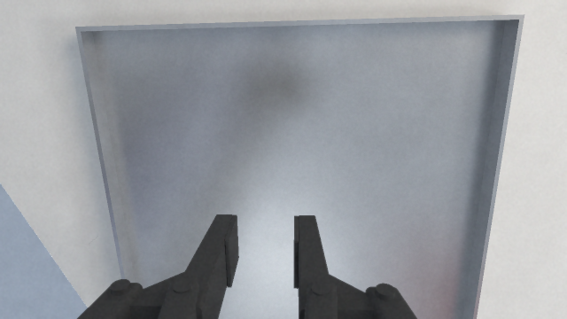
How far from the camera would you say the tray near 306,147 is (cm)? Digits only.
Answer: 26.6
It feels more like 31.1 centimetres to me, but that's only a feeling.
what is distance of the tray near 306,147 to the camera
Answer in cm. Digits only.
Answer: 26.6
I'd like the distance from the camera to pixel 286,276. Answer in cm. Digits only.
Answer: 29.9
